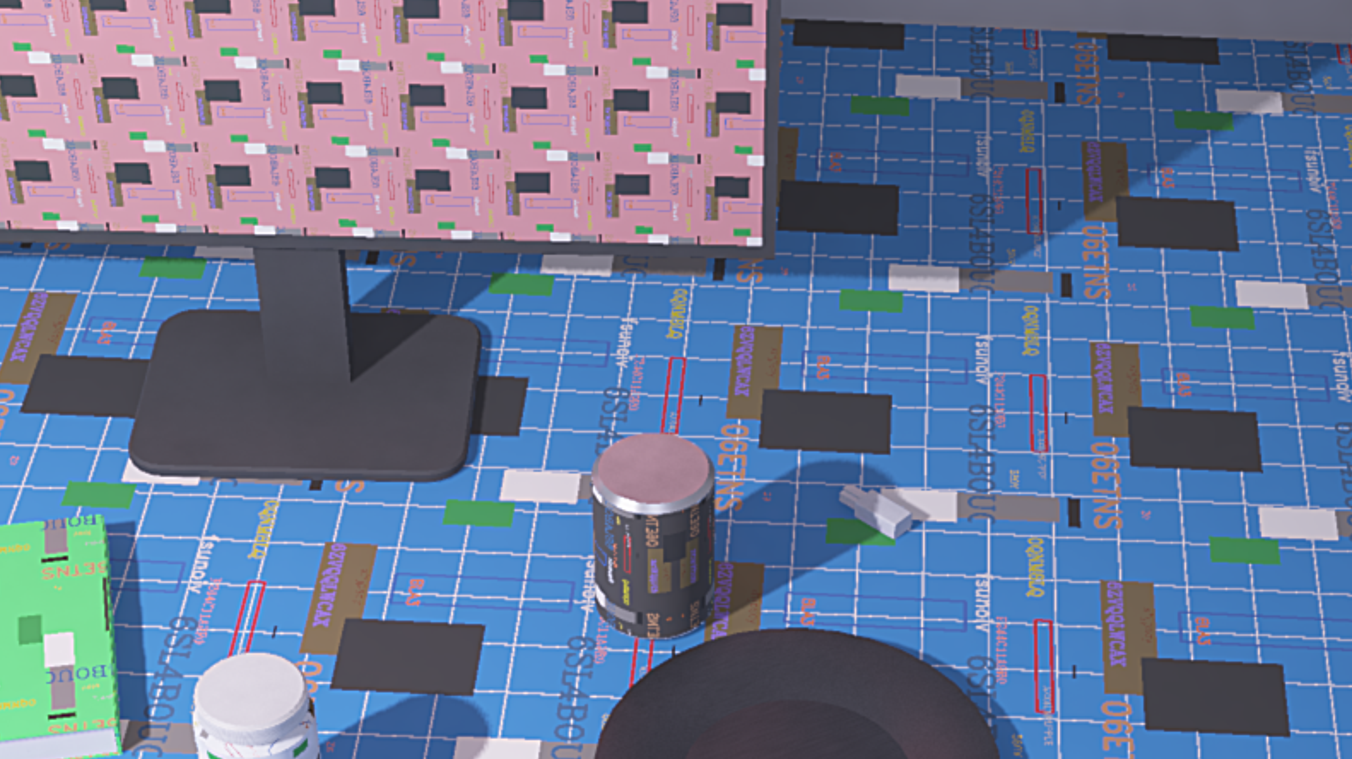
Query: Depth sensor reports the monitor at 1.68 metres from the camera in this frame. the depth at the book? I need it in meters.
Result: 1.62
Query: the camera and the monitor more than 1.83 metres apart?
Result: no
